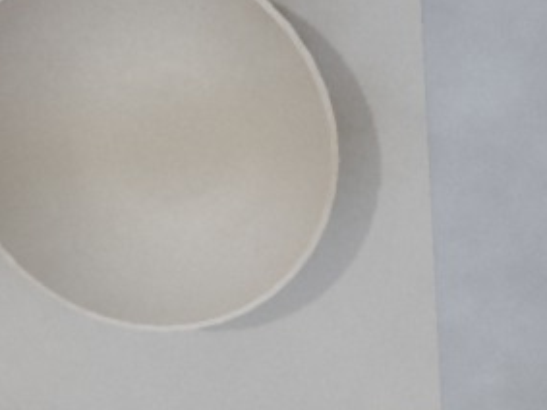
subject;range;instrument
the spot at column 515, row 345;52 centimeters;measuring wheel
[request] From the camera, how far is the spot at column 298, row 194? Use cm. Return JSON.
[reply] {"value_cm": 45.7}
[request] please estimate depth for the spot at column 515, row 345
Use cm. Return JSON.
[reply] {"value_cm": 52}
